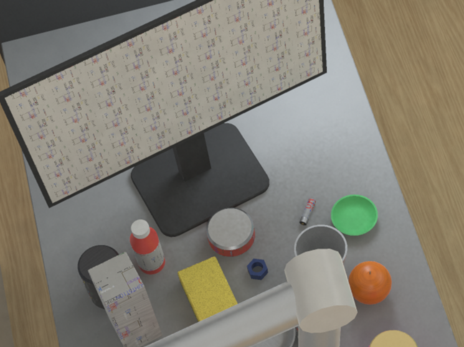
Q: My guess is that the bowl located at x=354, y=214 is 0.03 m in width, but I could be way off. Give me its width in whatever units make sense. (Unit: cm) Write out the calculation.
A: Depth: about 219.7 cm
Edge pixels: (331, 215), (377, 215)
Apparent size = 377 - 331 = 46 px
Focal length: about 1230 px
True size = depth * apparent size / focal length = 219.7 * 46 / 1230 = 8.2 cm
